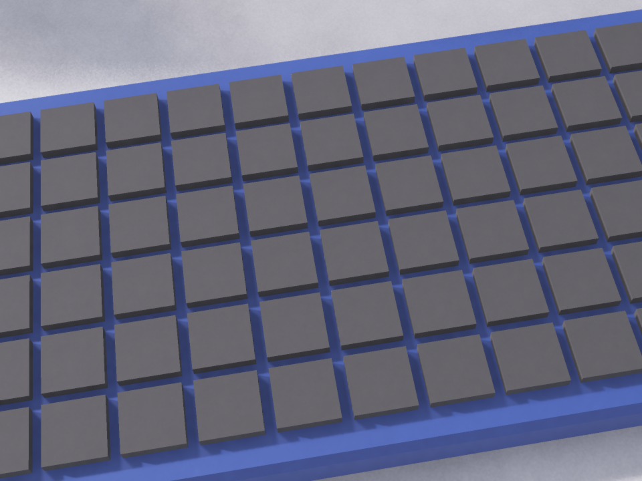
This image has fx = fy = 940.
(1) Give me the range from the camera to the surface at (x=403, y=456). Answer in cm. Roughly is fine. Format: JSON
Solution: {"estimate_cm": 23}
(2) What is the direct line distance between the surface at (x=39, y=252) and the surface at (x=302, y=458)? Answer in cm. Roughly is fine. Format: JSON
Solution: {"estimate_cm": 9}
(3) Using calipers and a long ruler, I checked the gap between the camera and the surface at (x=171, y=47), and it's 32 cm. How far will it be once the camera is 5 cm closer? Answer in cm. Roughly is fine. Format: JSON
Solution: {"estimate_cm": 27}
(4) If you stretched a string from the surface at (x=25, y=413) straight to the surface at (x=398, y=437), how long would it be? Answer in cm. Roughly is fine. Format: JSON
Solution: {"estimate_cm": 9}
